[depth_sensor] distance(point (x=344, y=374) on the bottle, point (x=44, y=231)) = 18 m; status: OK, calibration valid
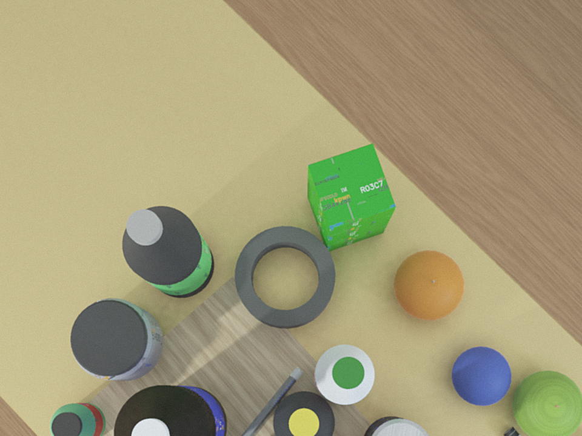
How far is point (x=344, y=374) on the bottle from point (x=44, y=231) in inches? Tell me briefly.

That 18 m doesn't fit this picture. I'd estimate 17.5 inches.

